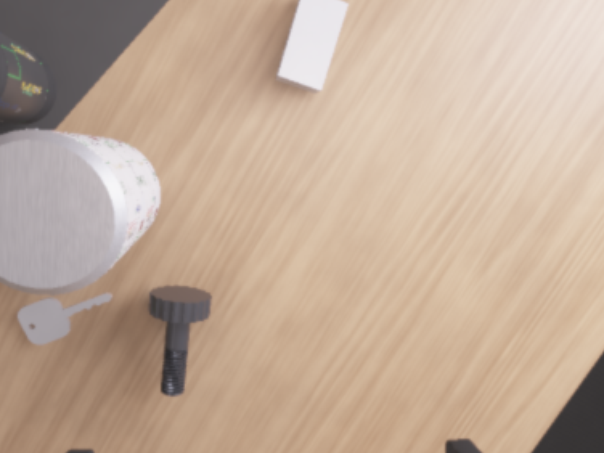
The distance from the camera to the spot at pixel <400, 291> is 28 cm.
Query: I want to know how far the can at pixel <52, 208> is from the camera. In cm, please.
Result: 15 cm.
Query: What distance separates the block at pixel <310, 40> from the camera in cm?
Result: 24 cm.
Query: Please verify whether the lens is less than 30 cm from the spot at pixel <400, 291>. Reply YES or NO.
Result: YES.
